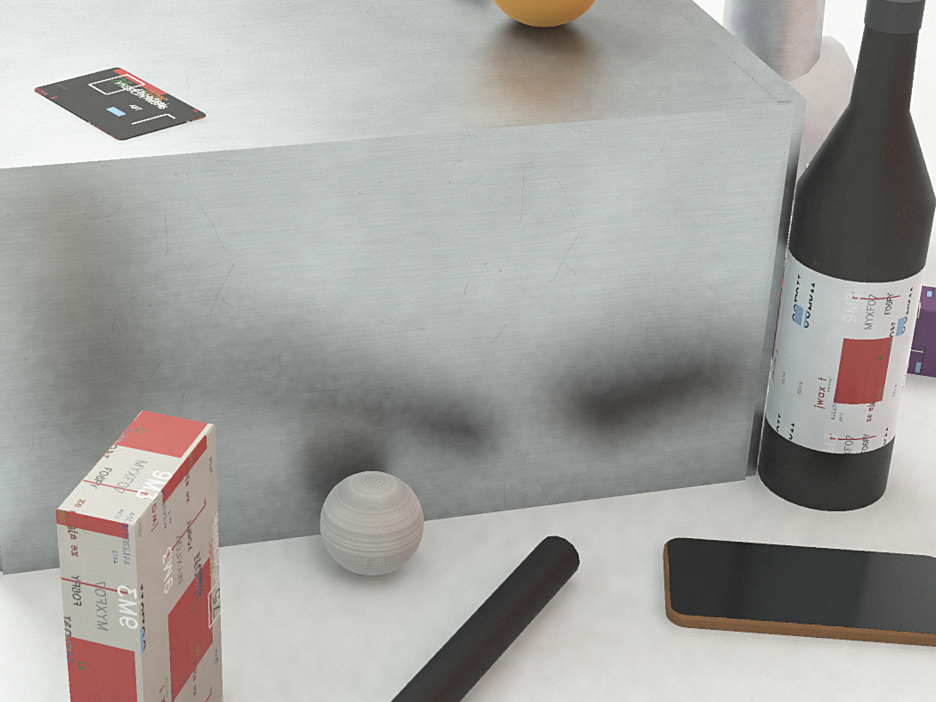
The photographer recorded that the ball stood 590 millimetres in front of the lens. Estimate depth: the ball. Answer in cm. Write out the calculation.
Depth = 59.0 cm (your figure)
So the depth is 59.0 cm.
